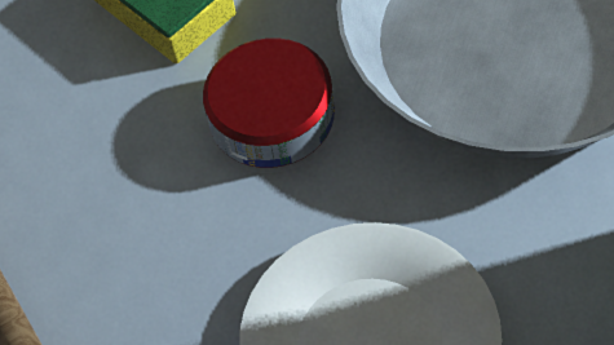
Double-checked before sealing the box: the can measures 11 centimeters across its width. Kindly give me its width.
11 centimeters

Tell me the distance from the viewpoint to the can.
about 104 centimeters

